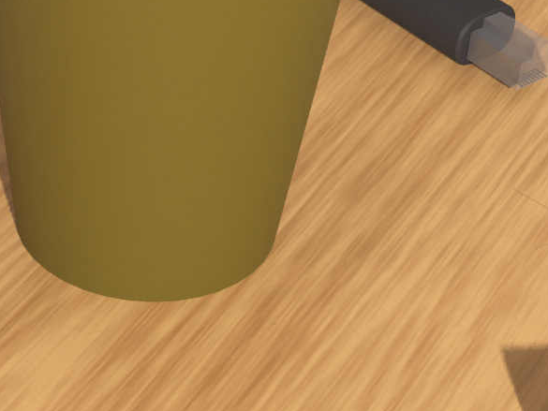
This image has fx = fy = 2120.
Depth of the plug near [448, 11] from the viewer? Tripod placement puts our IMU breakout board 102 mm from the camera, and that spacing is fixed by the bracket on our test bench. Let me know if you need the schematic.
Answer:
444 mm
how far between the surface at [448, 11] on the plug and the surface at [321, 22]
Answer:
97 mm
